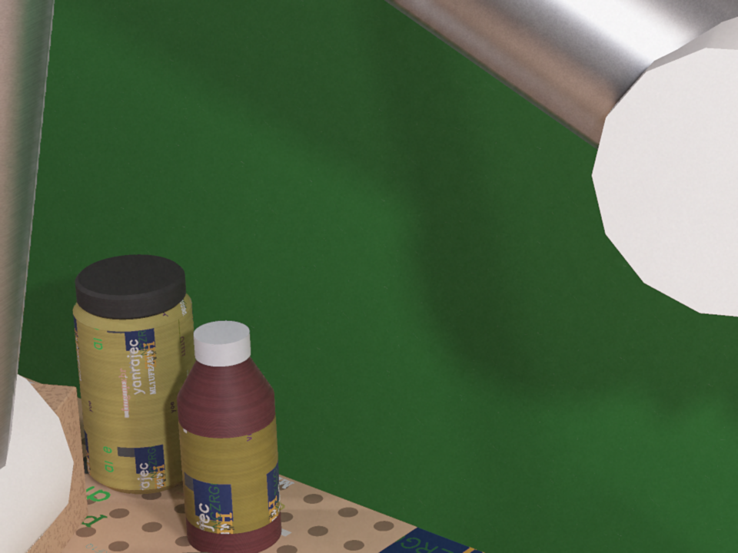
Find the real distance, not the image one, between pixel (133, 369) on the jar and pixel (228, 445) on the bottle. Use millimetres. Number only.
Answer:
90
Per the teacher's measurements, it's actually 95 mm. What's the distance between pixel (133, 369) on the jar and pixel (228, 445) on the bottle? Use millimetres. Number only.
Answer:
95
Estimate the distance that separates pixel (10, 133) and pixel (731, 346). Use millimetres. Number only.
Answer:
555
